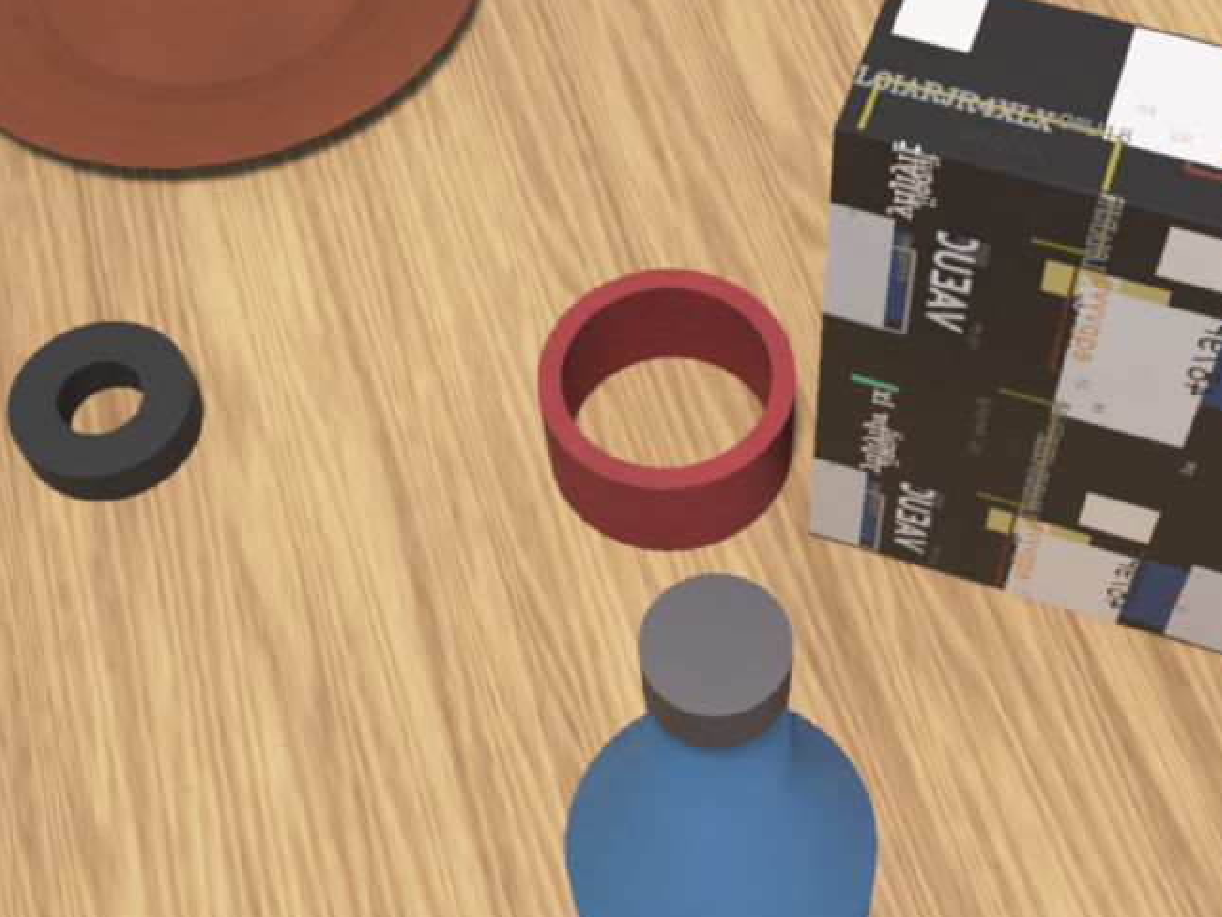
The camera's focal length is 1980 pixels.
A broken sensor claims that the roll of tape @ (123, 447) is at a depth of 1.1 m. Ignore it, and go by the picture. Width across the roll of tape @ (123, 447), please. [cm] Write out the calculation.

Distance ≈ 73.6 cm
Endpoints: (21, 453), (190, 369)
Apparent span = √((190 - 21)² + (453 - 369)²) = 189 px
Actual span = distance · apparent span / focal length = 73.6 · 189 / 1980 = 7.0 cm
